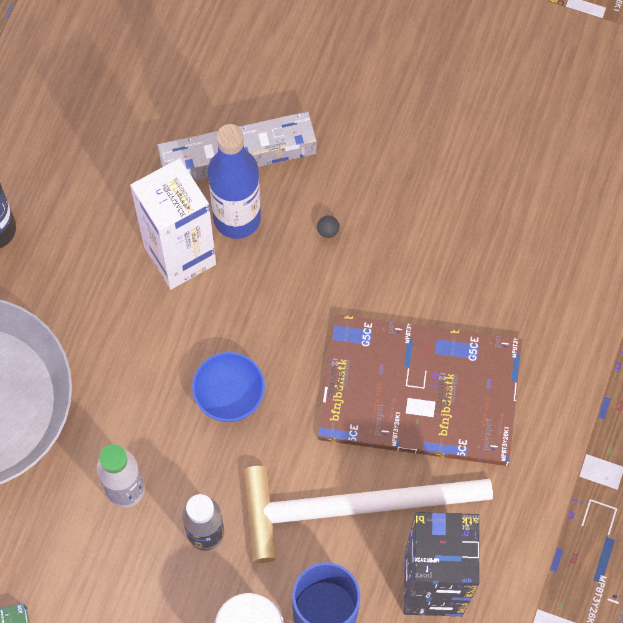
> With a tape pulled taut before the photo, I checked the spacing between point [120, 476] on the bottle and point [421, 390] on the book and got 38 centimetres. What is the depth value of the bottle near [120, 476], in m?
Roughly 1.88 m.
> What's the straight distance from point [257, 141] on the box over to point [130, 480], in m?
Roughly 0.47 m.
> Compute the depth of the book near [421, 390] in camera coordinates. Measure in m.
Roughly 2.03 m.
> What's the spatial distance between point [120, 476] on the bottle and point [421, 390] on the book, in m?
0.38 m.
